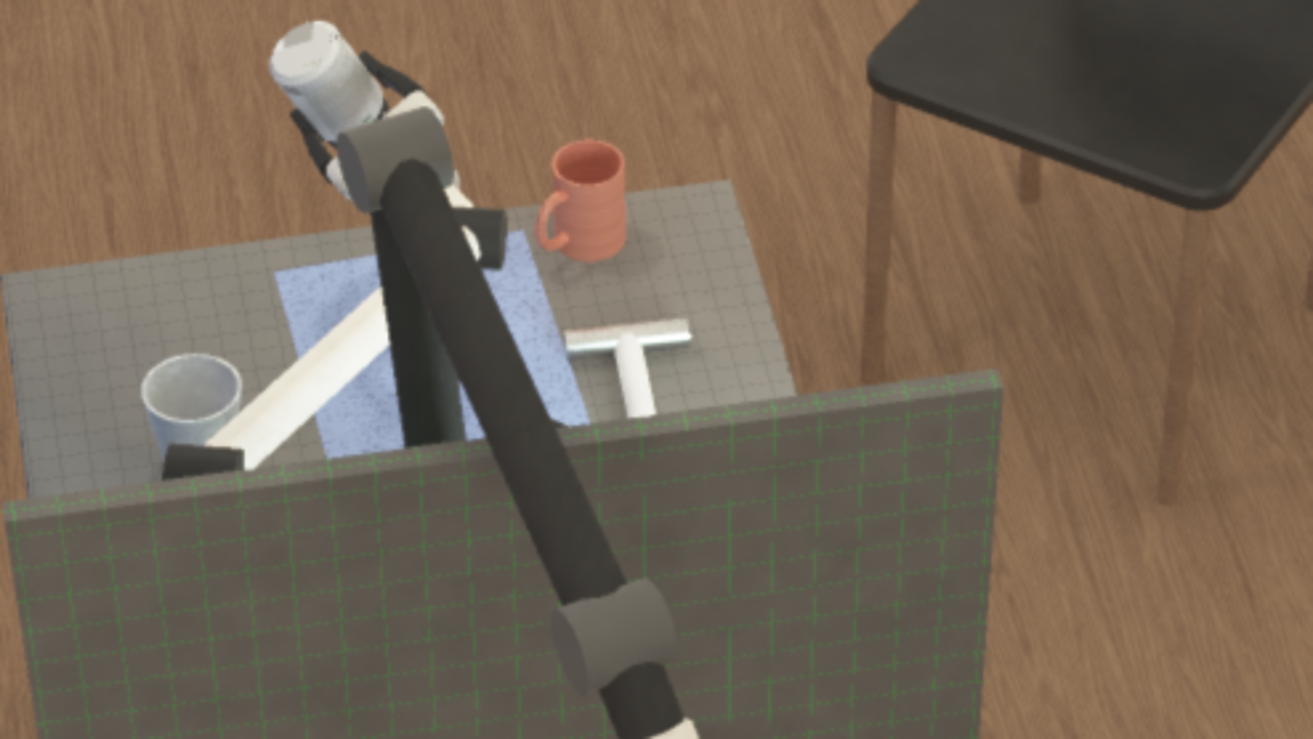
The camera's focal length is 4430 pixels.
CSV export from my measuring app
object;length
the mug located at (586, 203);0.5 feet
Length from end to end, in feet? 0.5
